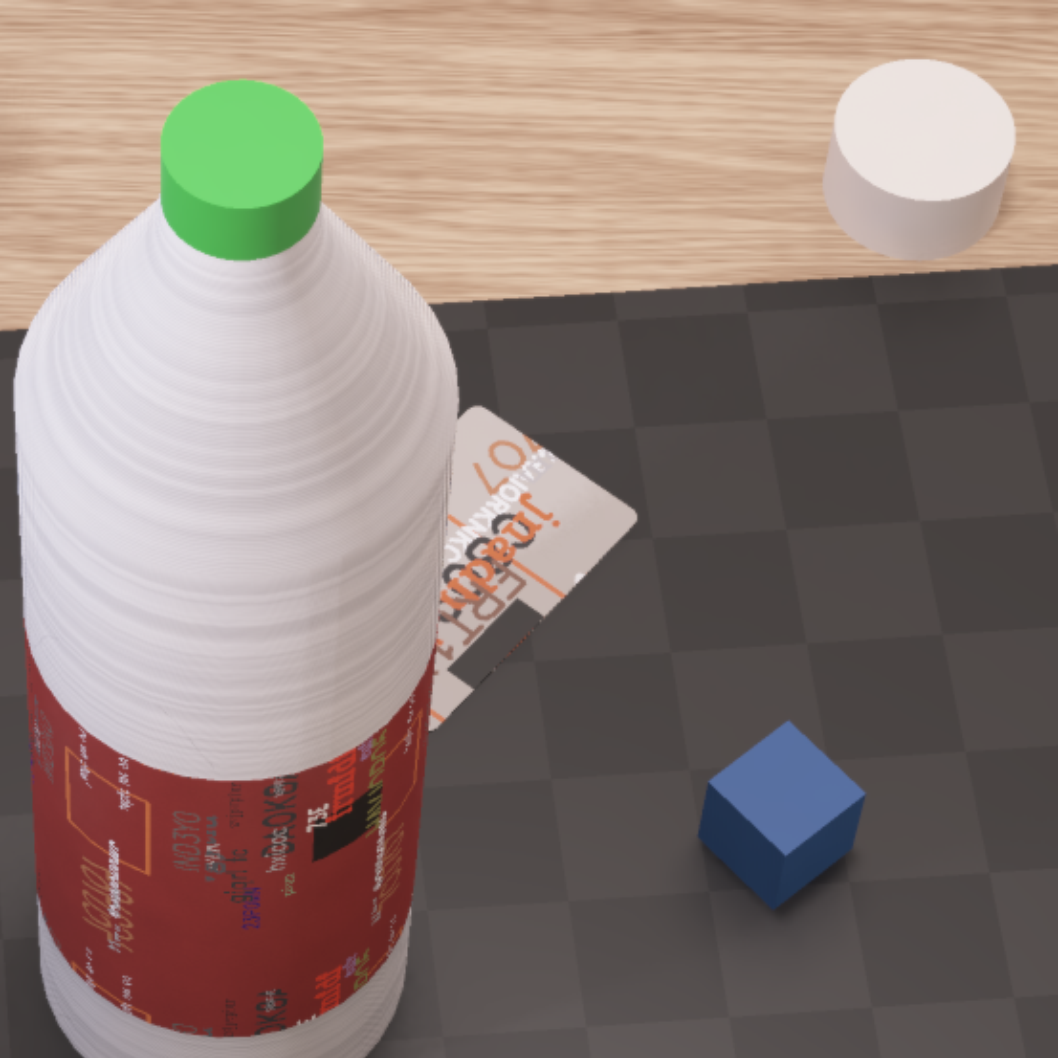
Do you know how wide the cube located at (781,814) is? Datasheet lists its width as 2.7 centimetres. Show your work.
Actual size ~ 2.7 cm (your figure)
There's nothing to calculate: the width is 2.7 cm.
